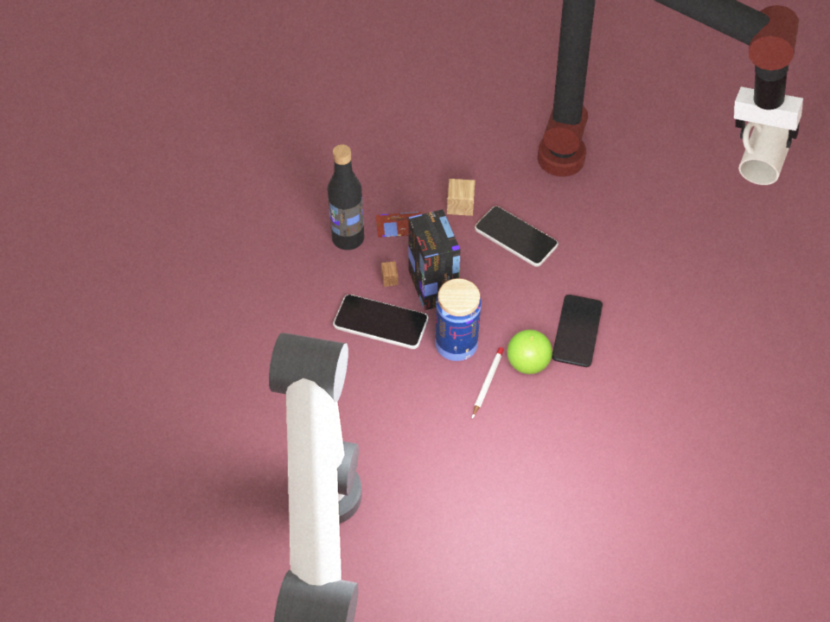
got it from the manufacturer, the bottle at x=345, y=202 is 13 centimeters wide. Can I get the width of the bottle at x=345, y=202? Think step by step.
Physical span: about 13.0 cm (your figure)
No estimate is needed, so the answer is 13.0 cm.
